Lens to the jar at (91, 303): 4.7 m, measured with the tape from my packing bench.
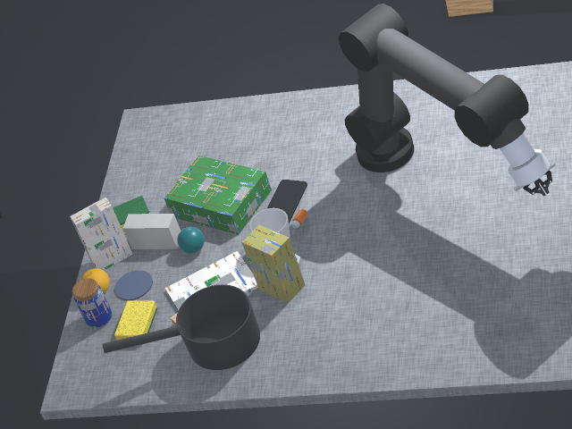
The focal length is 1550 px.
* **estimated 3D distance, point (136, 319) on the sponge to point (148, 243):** 0.3 m
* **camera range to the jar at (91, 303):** 4.7 m
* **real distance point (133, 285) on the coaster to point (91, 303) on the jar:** 0.2 m
